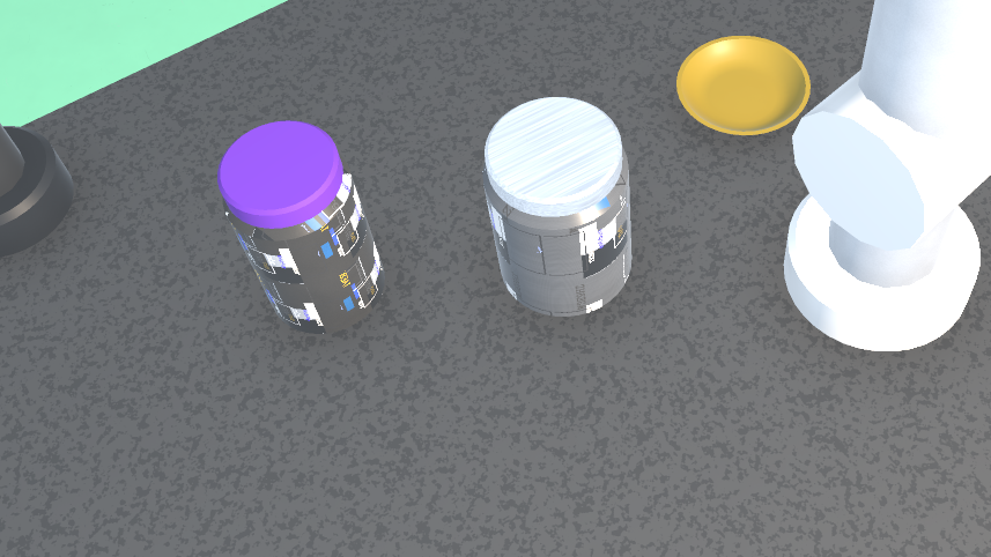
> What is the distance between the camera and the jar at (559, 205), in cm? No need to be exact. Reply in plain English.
I'd say 60 centimeters.
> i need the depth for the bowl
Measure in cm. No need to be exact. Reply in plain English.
I'd say 78 centimeters.
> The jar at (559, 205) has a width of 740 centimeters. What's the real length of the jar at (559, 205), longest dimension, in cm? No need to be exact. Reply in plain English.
Looks like 12 centimeters.
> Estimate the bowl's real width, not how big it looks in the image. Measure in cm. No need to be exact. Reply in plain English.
I'd estimate 8 centimeters.
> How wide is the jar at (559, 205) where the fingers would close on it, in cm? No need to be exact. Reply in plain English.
It looks closer to 7 centimeters, so I'd double-check that 740 centimeters.
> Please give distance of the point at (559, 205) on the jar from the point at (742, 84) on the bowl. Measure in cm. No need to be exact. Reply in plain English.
Straight line: 23 centimeters.
